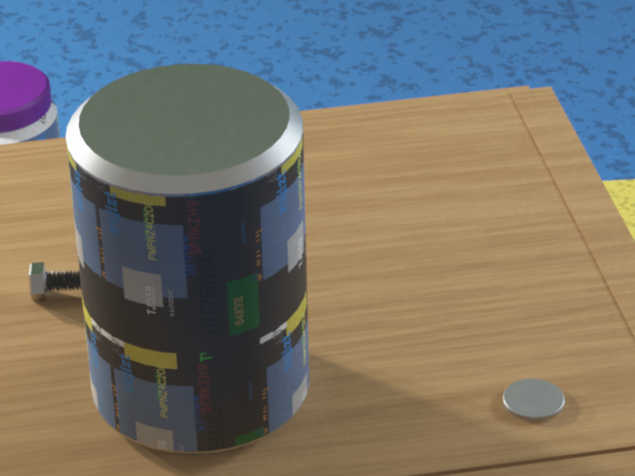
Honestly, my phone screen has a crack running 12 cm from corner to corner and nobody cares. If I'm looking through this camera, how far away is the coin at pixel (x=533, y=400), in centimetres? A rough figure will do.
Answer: 69
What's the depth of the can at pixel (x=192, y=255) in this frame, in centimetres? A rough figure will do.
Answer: 62
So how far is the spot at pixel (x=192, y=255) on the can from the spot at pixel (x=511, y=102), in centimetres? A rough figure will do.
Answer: 26
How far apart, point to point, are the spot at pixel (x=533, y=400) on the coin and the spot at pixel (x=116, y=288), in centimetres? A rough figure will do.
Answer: 15
